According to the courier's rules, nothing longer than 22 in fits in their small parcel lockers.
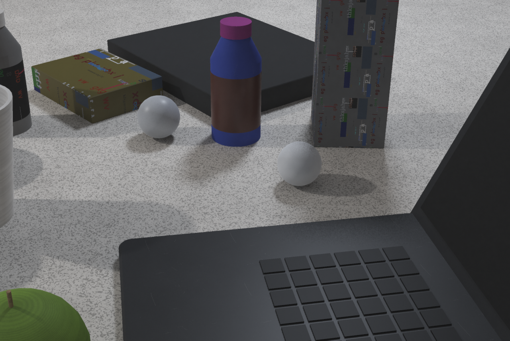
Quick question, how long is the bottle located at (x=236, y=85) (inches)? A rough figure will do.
5 in
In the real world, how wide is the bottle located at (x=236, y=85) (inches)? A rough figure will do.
2 in
